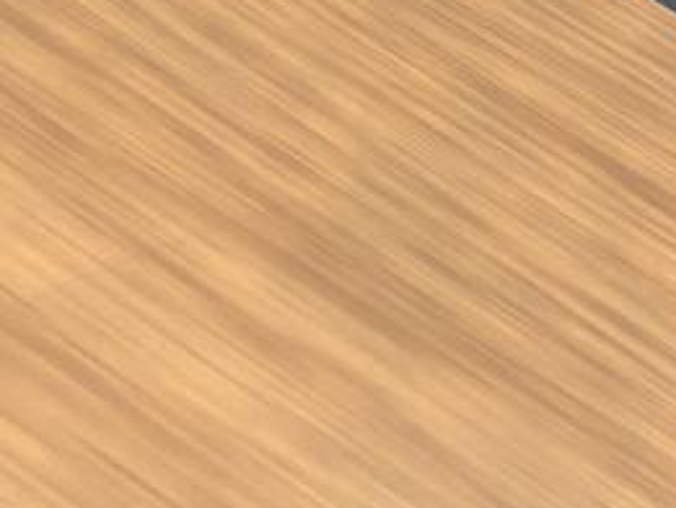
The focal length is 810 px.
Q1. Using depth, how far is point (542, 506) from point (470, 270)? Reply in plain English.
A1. The distance is about 8.5 cm.

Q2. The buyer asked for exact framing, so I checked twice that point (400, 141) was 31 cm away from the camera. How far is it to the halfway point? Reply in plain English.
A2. Going by the figure you gave, it's 15.5 cm.

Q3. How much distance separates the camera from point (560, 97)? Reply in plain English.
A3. 36 cm from the camera.

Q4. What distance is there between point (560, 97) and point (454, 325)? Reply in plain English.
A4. 14.9 cm

